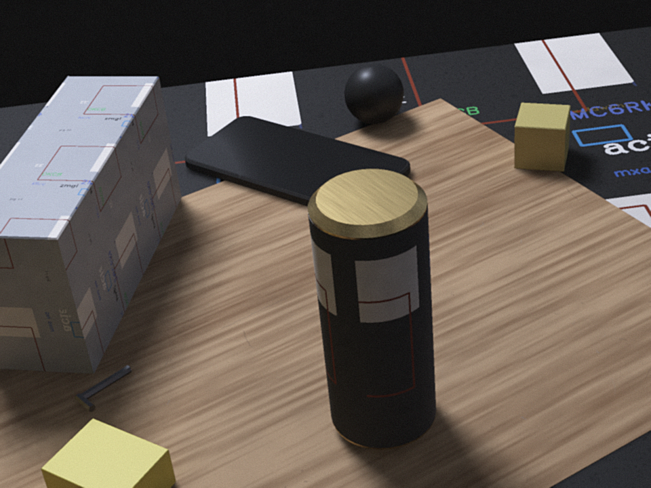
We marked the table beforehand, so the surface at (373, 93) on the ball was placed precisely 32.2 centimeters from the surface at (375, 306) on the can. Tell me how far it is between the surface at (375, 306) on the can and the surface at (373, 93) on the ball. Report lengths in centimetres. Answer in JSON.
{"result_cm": 32.2}
